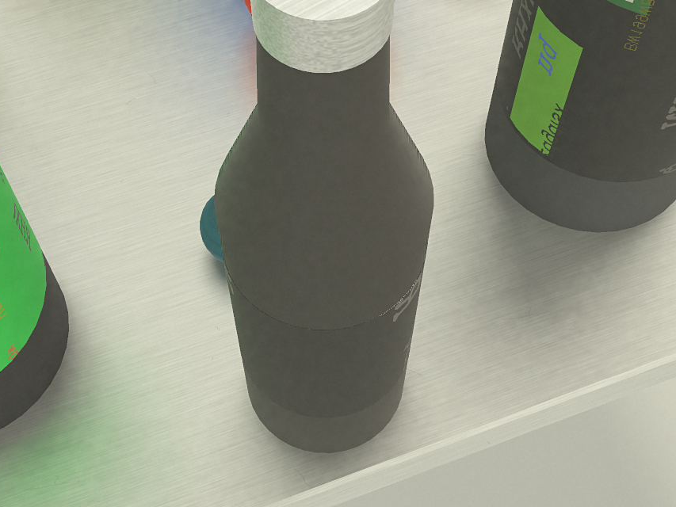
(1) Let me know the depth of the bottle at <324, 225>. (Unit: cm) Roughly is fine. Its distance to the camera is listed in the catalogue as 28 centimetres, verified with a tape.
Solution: 28 centimetres.
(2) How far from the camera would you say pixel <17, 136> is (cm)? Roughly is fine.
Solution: 48 centimetres.
